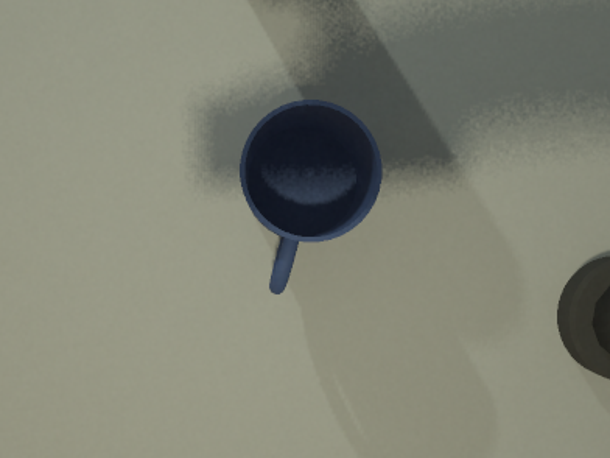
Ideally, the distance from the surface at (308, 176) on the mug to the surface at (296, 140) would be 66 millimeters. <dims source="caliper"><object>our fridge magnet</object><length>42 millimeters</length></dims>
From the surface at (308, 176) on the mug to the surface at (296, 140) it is 27 millimeters.
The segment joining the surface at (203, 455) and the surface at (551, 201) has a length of 314 millimeters.
